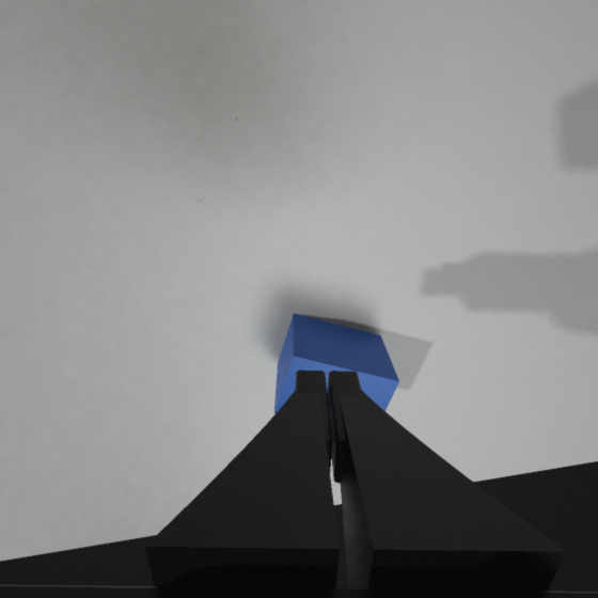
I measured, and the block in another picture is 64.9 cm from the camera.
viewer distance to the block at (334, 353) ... 22.1 cm
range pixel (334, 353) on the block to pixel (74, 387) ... 19.1 cm
